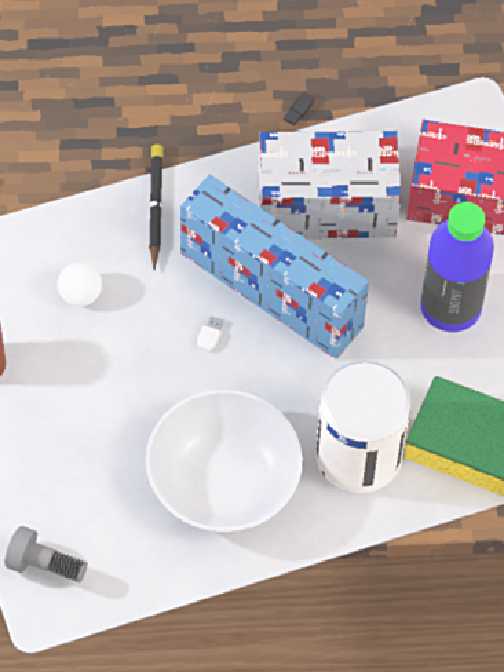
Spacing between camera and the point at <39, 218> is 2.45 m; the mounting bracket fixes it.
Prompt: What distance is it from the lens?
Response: 2.45 m

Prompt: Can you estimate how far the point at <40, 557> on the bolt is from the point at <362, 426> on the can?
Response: 0.29 m

